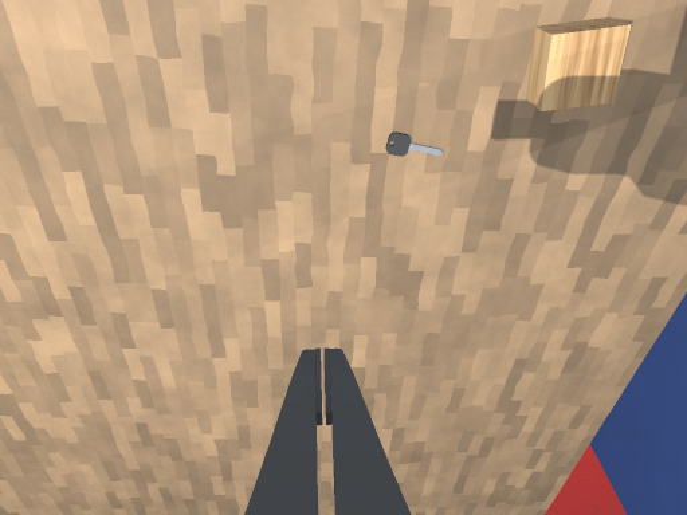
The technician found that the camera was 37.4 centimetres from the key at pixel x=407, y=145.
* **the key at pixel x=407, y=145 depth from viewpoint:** 37.4 centimetres
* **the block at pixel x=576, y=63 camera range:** 31.5 centimetres
